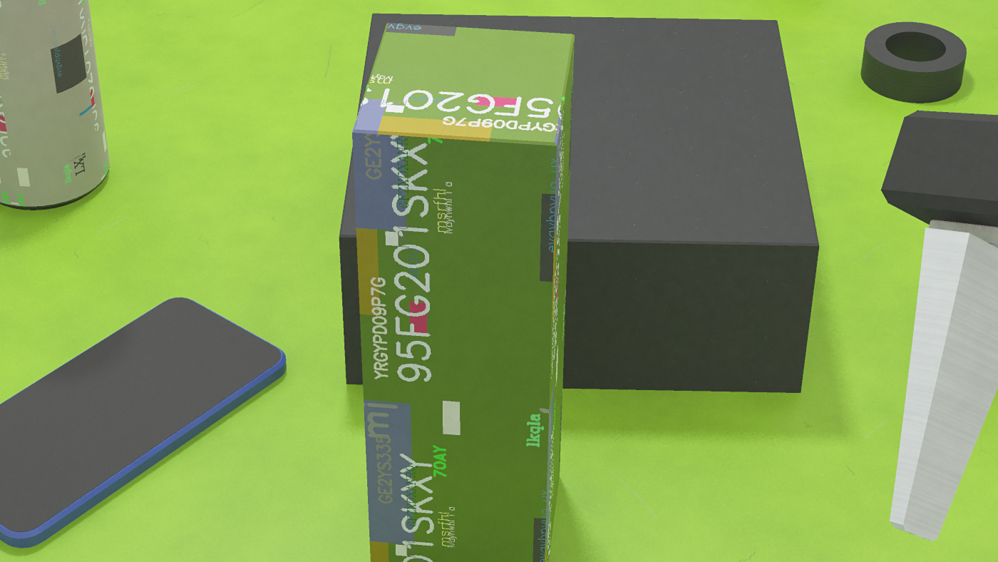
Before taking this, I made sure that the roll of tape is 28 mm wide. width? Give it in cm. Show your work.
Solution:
Actual span = 2.8 cm (as stated)
Answer: 2.8 cm
